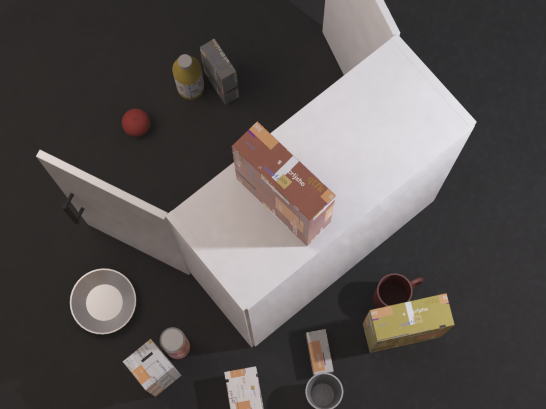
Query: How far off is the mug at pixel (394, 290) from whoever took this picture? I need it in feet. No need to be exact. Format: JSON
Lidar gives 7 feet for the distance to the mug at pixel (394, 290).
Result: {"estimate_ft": 7}
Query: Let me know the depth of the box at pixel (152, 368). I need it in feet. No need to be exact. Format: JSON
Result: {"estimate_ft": 6}
